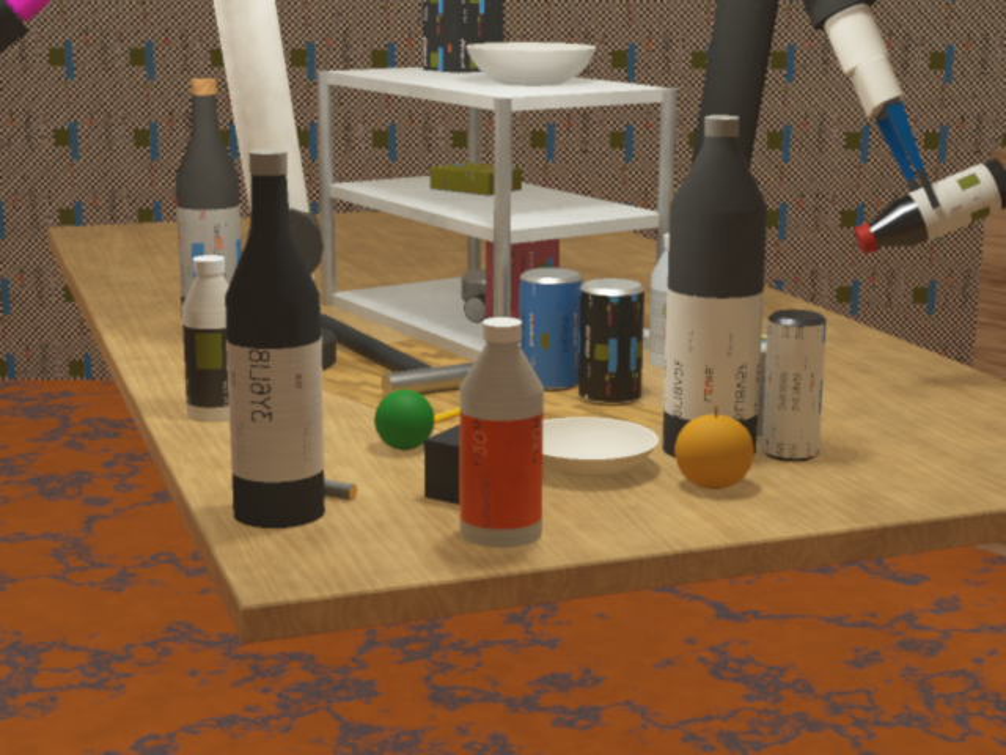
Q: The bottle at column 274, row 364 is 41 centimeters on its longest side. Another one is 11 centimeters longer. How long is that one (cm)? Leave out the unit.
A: 52
